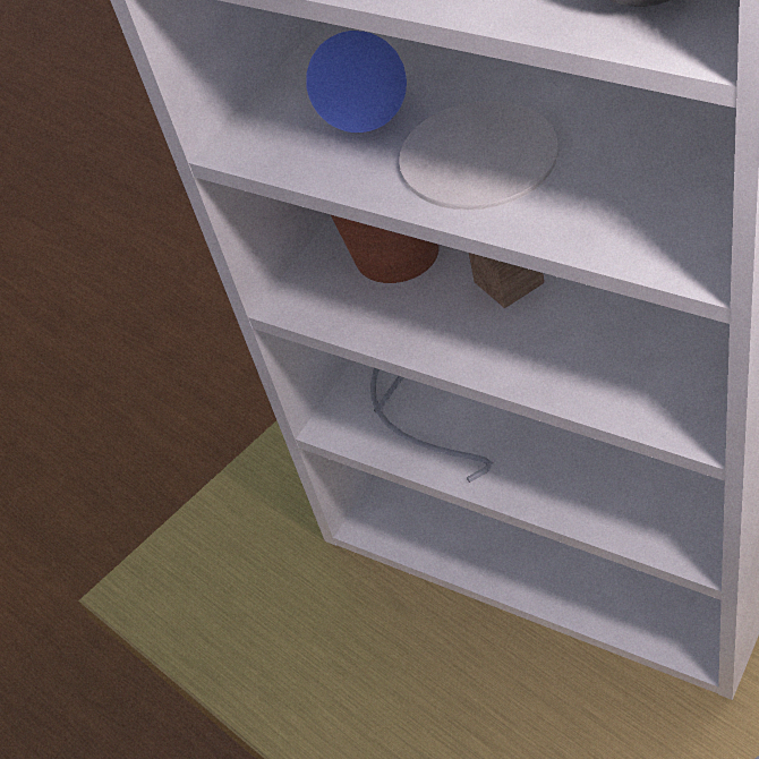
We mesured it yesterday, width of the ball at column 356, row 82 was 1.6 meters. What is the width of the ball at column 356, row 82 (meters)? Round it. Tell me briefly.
That 1.6 meters doesn't fit this picture. I'd estimate 0.06 meters.
